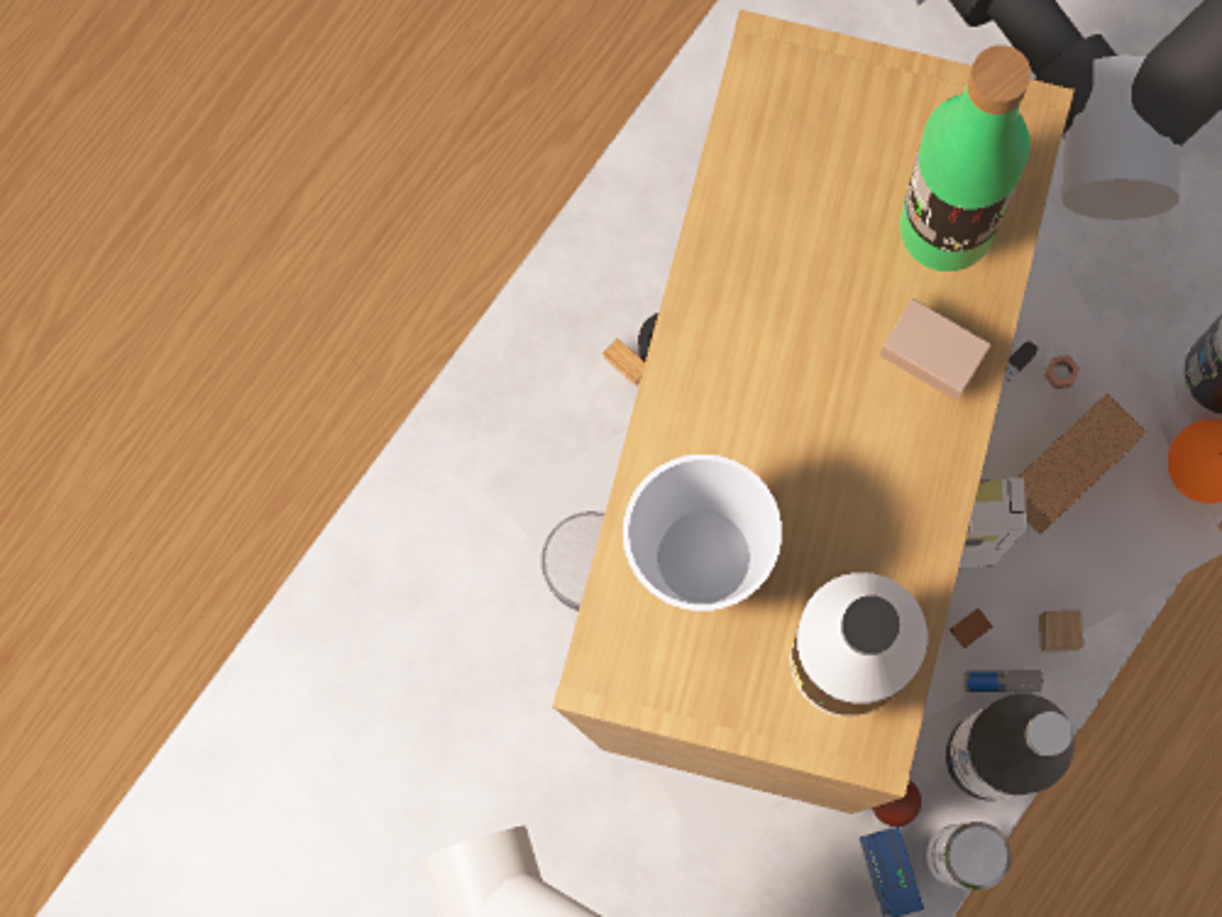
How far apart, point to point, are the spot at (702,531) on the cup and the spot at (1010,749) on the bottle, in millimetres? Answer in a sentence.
That's roughly 354 mm.
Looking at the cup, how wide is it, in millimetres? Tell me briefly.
Close to 89 mm.
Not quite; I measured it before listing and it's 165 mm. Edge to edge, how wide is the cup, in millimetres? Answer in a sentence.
It's 165 mm.
